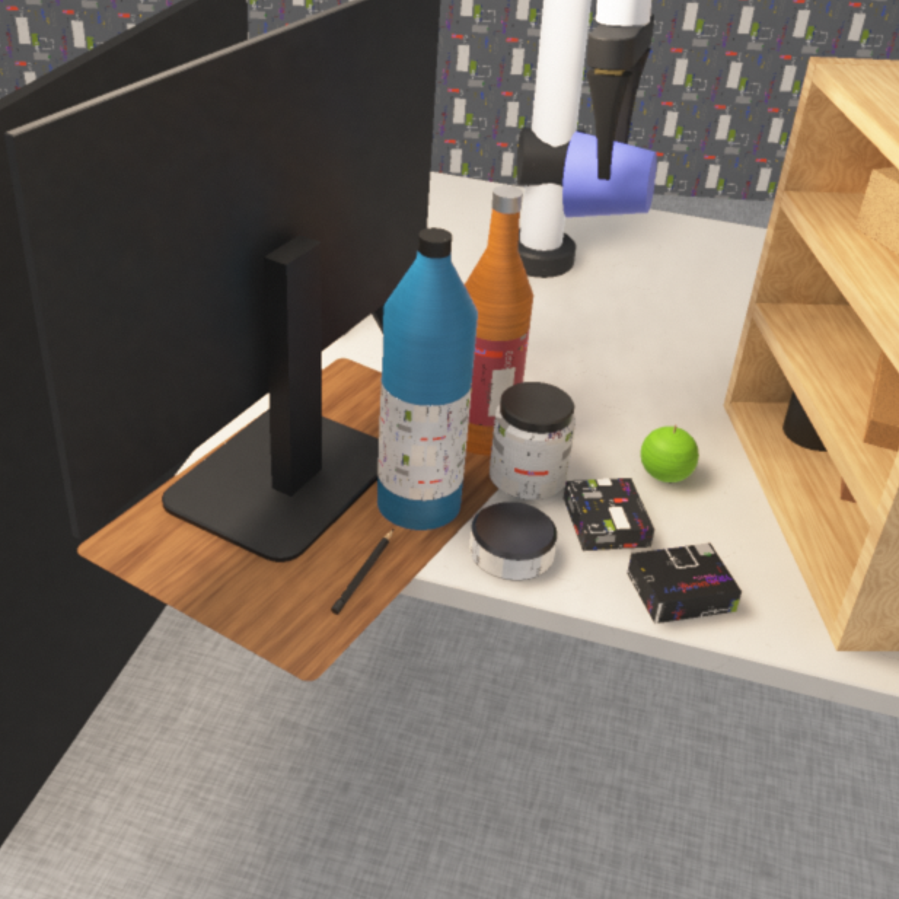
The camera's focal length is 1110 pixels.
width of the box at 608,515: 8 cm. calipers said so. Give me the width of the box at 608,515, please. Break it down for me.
True span = 8.0 cm (as stated)
There's nothing to calculate: the width is 8.0 cm.
